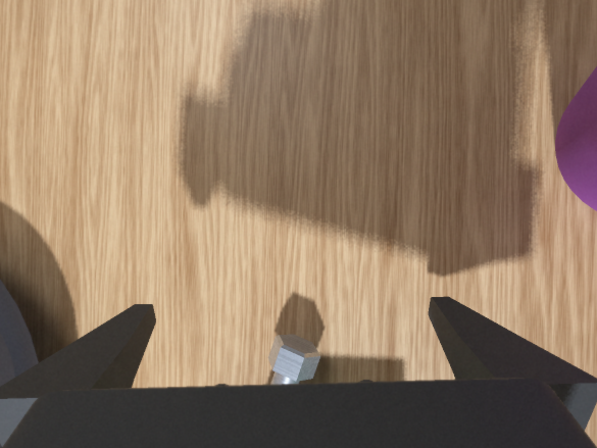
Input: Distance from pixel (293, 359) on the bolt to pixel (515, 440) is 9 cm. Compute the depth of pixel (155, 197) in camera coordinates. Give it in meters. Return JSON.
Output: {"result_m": 0.181}
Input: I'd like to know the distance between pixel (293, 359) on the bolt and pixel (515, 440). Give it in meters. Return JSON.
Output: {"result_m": 0.09}
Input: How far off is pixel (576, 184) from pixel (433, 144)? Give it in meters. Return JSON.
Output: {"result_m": 0.049}
